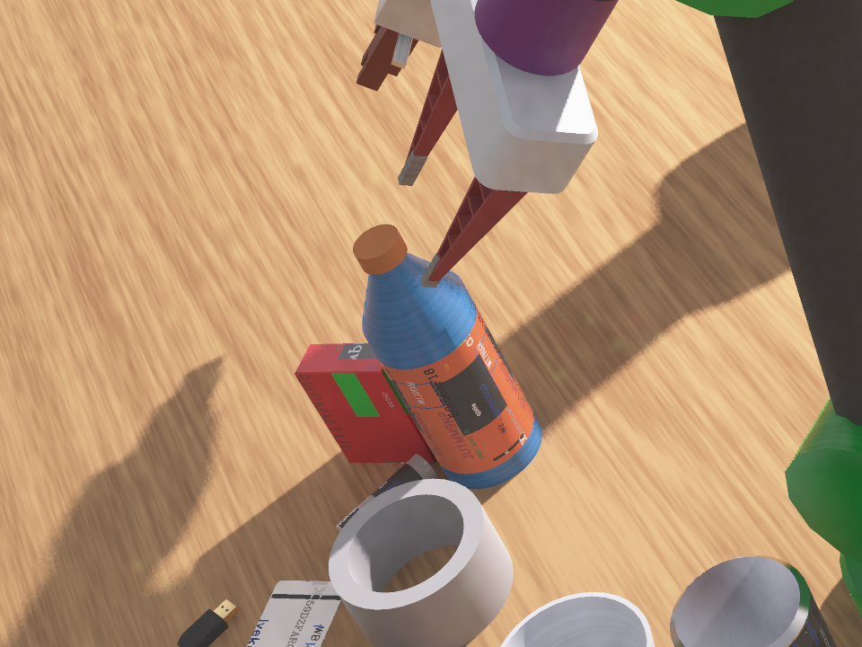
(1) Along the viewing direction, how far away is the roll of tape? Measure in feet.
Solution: 4.8 feet
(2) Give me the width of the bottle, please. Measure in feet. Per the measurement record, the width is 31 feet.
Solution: 31 feet can't be right. It looks like about 0.2 feet.
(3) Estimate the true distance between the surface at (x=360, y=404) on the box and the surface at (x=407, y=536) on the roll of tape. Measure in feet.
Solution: 0.3 feet
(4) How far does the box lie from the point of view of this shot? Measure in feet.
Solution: 5 feet
